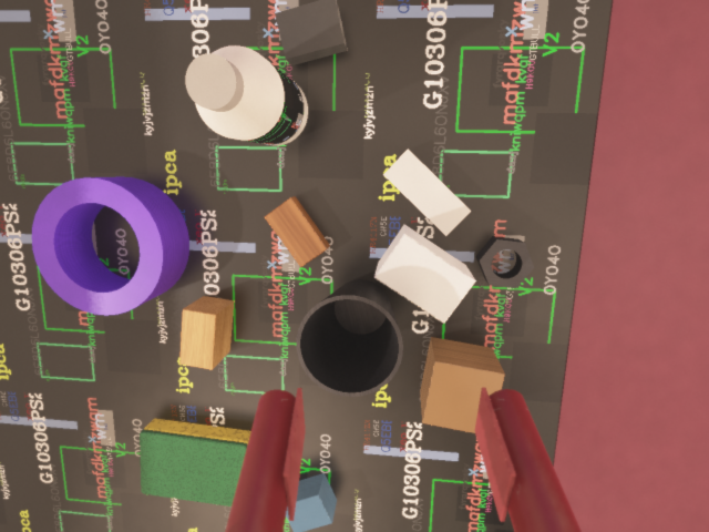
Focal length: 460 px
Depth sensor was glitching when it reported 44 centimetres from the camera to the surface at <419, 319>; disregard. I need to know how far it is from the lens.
41.3 centimetres

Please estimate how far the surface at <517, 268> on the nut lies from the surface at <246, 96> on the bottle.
25.1 centimetres

